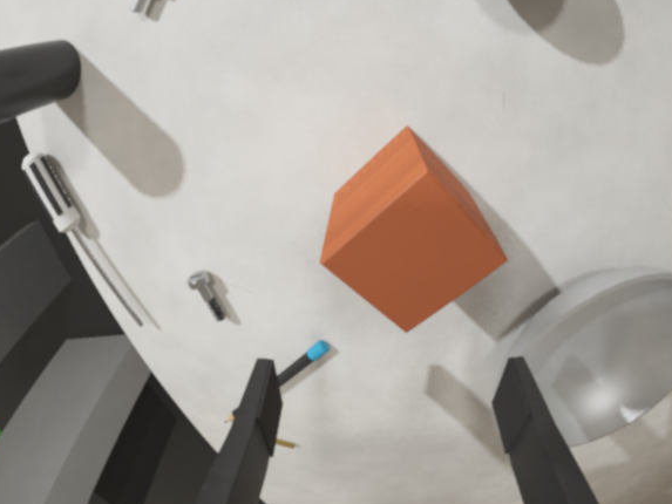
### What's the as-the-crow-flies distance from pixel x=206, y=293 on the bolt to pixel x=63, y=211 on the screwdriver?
87 millimeters

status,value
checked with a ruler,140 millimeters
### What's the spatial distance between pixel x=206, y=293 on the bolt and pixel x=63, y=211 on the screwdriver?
140 millimeters

